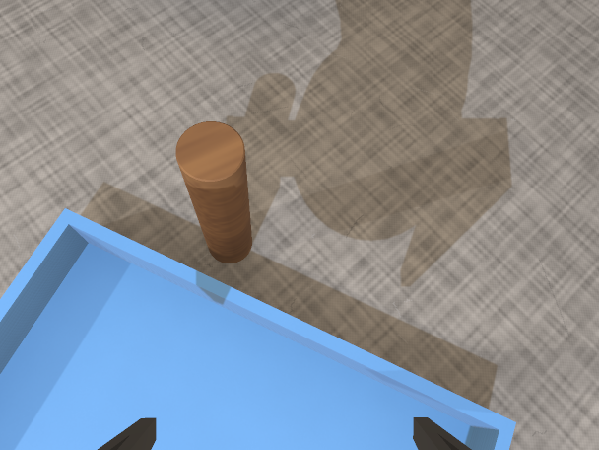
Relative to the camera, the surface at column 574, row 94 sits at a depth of 10.7 inches.
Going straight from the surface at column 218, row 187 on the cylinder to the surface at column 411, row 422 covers 5.1 inches.
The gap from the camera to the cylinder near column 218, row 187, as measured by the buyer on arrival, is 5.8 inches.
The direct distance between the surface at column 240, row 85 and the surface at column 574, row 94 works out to 7.5 inches.
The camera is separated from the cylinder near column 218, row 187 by 5.8 inches.
